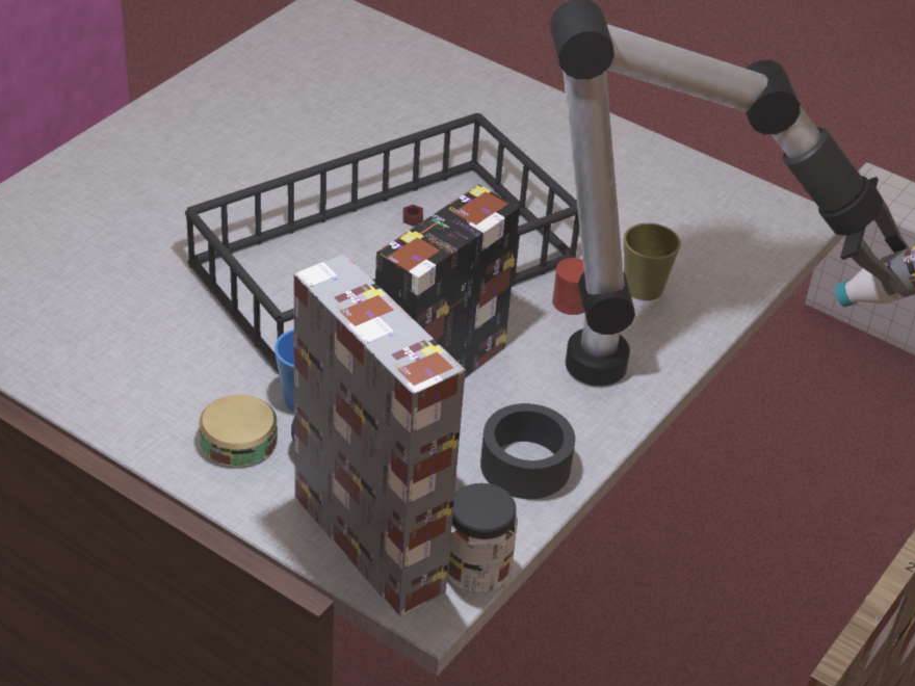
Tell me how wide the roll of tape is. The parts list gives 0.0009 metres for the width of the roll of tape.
It looks closer to 0.1 metres, so I'd double-check that 0.0009 metres.
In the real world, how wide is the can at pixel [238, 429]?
0.08 metres
